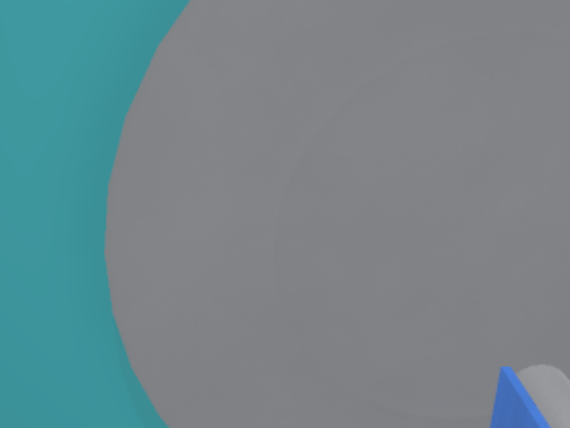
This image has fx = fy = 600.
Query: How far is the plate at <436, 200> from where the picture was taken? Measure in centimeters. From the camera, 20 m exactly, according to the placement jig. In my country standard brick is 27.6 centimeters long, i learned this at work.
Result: 20 m can't be right. It looks like about 20.4 centimeters.
